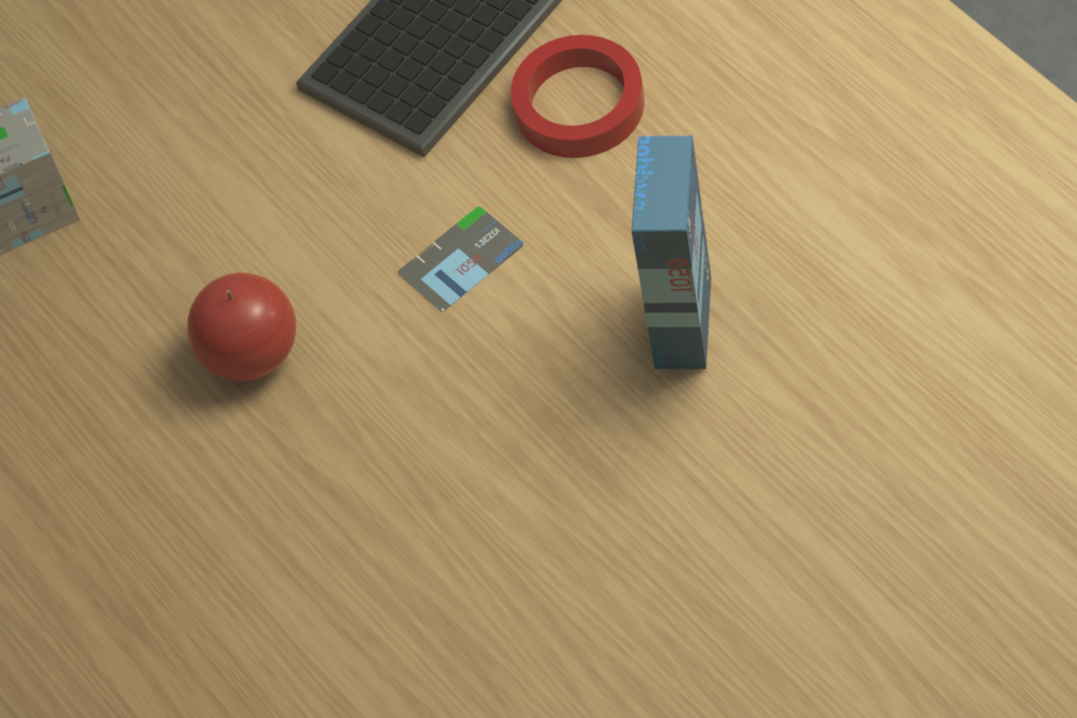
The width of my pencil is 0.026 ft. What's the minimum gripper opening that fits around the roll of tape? 0.3 ft
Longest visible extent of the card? 0.3 ft
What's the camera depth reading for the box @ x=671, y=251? 6.6 ft
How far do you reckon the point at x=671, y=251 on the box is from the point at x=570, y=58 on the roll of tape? 1.1 ft
